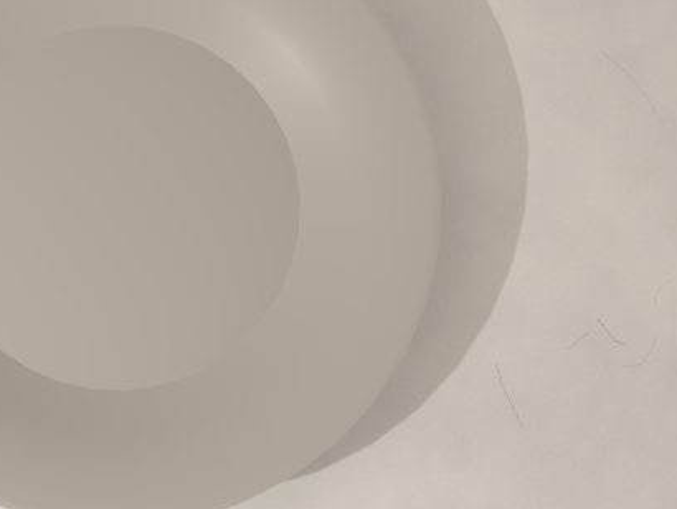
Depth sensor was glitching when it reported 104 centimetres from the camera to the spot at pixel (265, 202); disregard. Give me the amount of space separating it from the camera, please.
135 centimetres
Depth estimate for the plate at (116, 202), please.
134 centimetres
